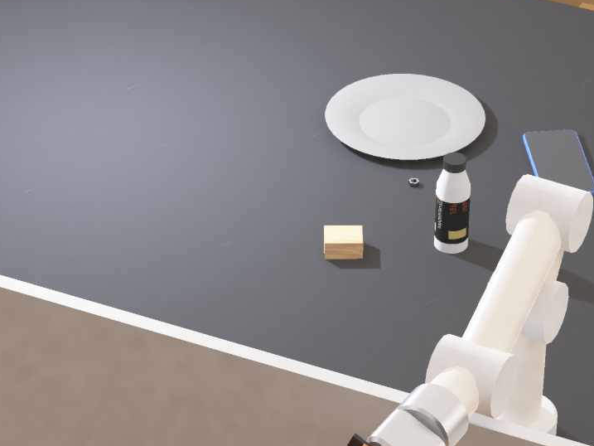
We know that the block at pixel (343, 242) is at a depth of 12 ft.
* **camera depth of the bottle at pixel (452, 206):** 12 ft
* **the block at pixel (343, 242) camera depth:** 12 ft
